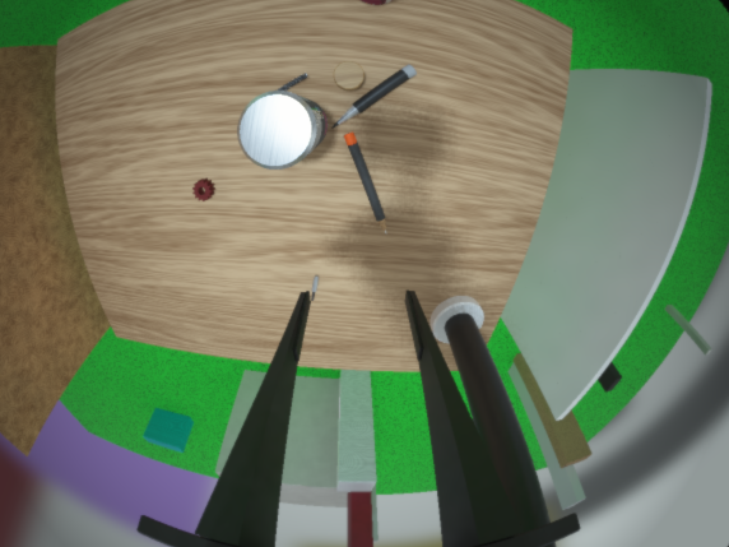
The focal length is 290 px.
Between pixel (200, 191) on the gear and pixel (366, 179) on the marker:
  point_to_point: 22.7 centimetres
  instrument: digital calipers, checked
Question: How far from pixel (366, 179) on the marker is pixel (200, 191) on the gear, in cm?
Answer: I get 22.7 centimetres.

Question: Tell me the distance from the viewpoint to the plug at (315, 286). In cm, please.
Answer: It's 42.6 centimetres away.

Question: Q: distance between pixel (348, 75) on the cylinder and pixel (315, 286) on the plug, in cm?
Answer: I get 29.4 centimetres.

